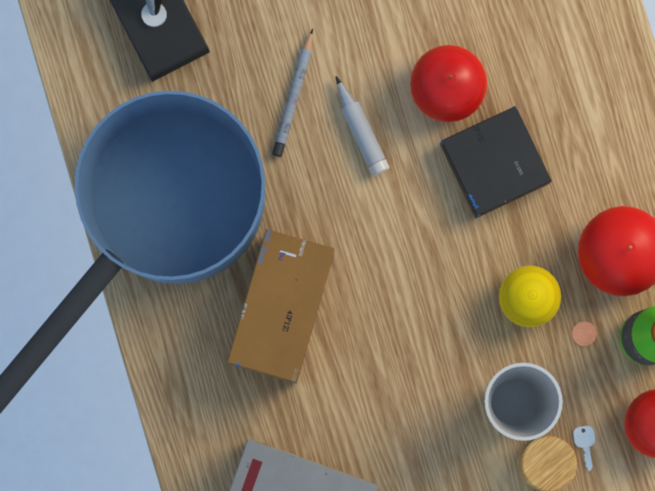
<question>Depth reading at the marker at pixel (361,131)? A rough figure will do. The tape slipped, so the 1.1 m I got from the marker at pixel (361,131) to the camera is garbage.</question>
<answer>approximately 2 m</answer>
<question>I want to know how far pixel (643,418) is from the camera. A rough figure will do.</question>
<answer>approximately 1.9 m</answer>
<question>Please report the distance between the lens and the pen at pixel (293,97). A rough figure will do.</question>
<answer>approximately 2 m</answer>
